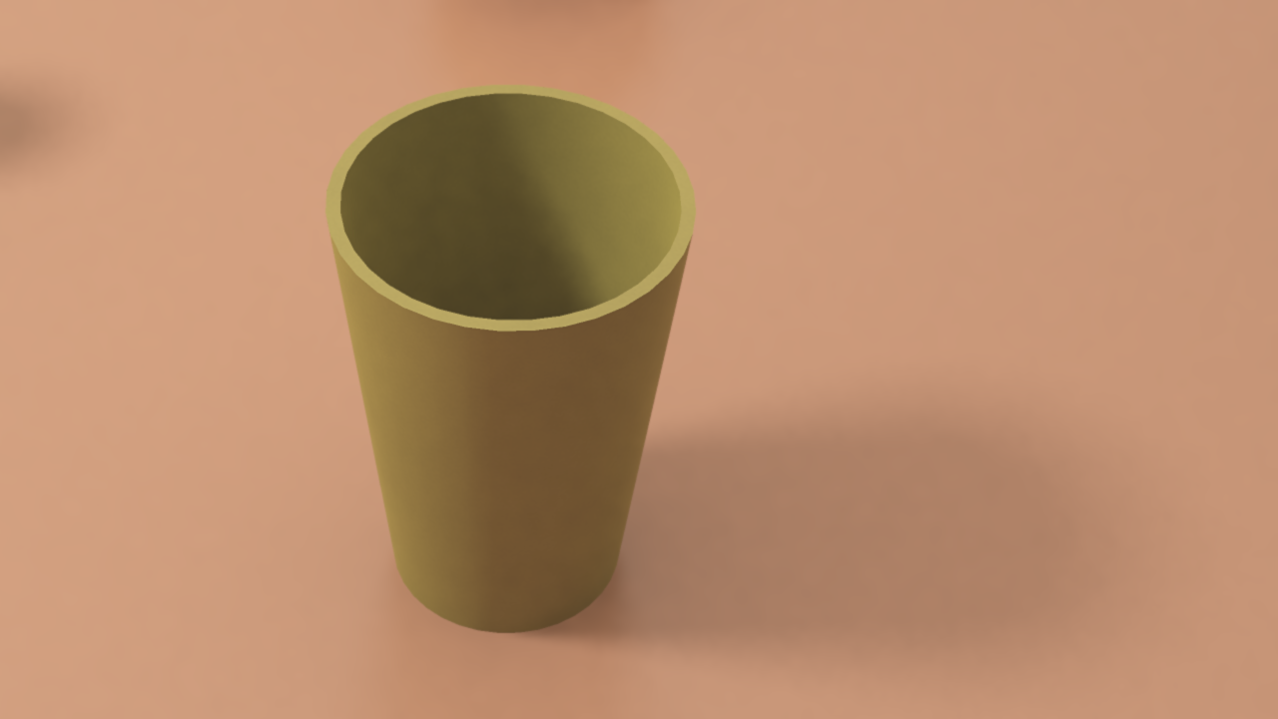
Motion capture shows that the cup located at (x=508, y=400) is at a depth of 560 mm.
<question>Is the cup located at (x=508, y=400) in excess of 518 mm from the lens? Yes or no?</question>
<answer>Yes.</answer>
